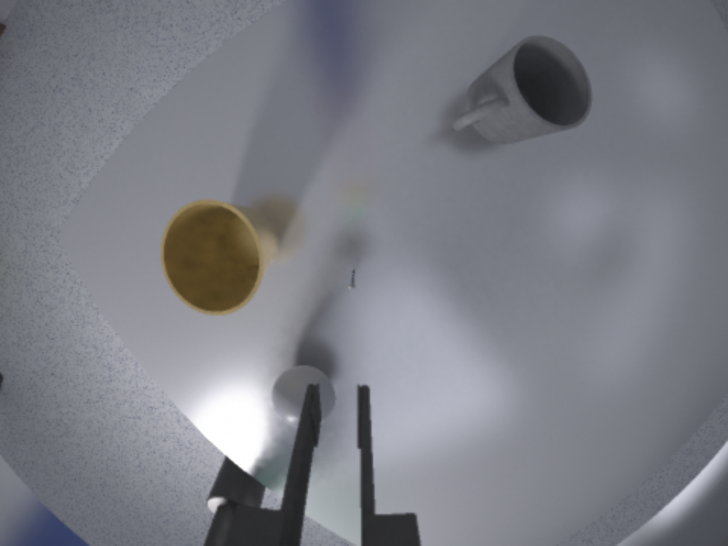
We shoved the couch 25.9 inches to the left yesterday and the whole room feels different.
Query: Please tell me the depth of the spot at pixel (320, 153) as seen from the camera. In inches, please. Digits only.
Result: 11.1
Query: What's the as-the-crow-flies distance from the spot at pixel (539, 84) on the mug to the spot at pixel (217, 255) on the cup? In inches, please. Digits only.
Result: 13.7
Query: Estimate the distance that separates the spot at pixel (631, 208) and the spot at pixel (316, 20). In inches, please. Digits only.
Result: 16.8
